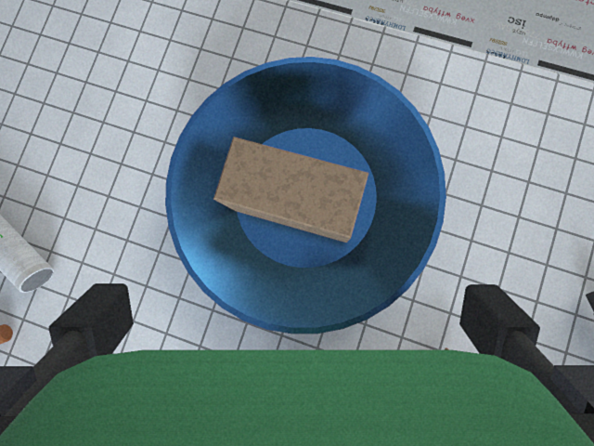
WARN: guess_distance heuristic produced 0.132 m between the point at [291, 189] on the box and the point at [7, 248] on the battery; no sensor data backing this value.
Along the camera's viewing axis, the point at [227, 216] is 0.204 m out.
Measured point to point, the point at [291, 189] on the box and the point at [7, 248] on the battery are 0.16 m apart.
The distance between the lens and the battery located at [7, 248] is 0.203 m.
